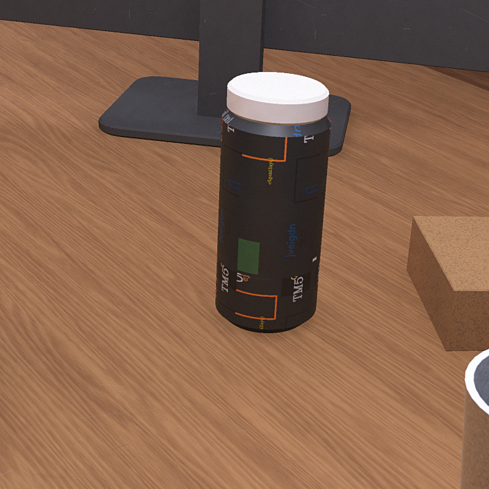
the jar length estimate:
15.4cm.
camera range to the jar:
57.8cm.
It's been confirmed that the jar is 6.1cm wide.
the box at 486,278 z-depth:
62.9cm.
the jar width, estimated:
6.1cm.
